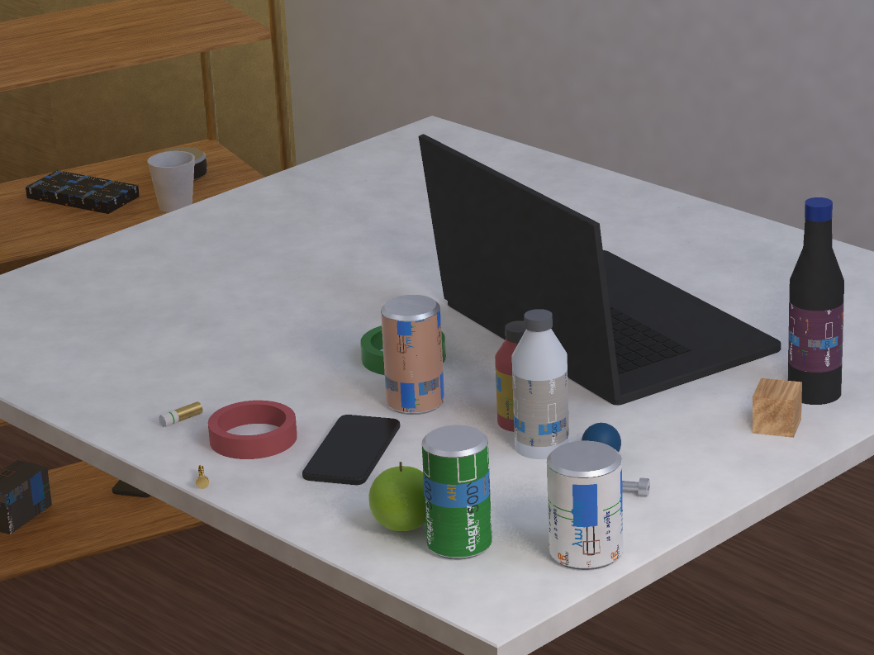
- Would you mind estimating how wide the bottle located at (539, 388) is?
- 0.06 meters
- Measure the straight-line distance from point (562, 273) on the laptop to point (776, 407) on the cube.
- 0.28 meters
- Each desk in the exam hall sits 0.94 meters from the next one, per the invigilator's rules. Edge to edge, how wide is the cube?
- 0.05 meters
